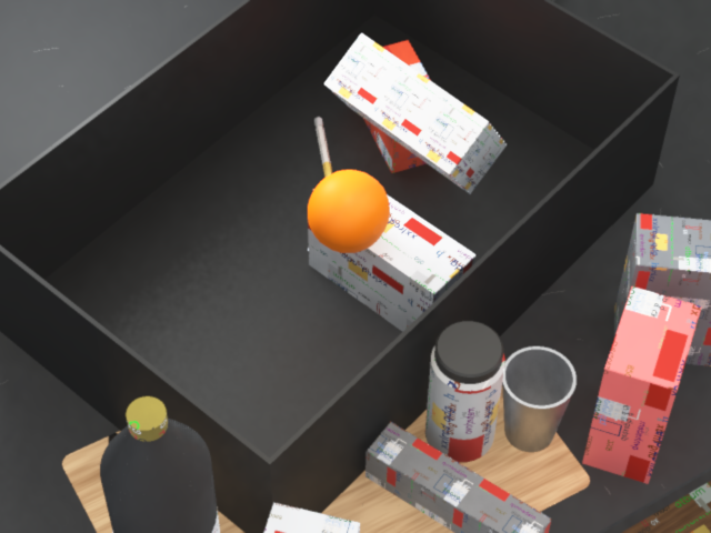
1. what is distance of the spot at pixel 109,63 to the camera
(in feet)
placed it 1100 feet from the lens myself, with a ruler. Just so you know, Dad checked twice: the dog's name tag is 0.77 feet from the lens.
1100 feet can't be right. It looks like about 6.1 feet.
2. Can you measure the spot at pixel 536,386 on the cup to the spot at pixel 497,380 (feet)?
0.4 feet
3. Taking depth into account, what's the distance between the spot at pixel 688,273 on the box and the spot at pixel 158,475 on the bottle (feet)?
1.8 feet
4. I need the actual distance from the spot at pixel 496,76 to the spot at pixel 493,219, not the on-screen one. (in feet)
0.6 feet
